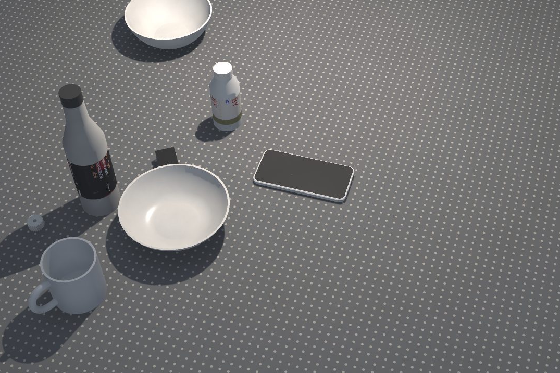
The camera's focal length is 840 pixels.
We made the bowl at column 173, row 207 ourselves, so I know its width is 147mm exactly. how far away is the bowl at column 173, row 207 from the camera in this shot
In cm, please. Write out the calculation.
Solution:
Real size ≈ 14.7 cm (your figure)
Edge pixels: (118, 207), (228, 207)
Size in pixels = 228 − 118 = 110 px
Depth = focal length × real size / size in pixels = 840 × 14.7 / 110 = 112.3 cm
